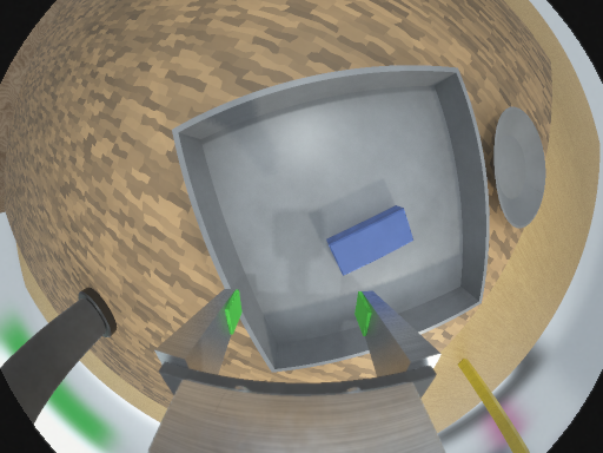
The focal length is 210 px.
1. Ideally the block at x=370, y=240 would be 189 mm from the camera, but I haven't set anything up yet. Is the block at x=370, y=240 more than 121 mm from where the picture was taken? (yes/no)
yes
